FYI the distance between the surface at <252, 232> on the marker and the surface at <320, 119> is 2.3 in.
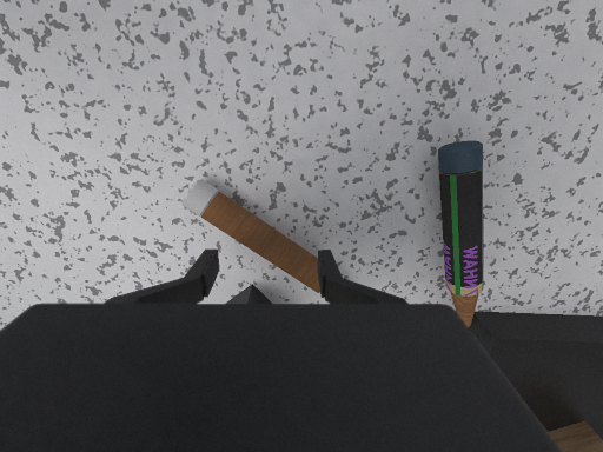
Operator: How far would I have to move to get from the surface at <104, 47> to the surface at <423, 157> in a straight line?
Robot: 5.6 in
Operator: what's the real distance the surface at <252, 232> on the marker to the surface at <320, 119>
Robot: 2.3 in
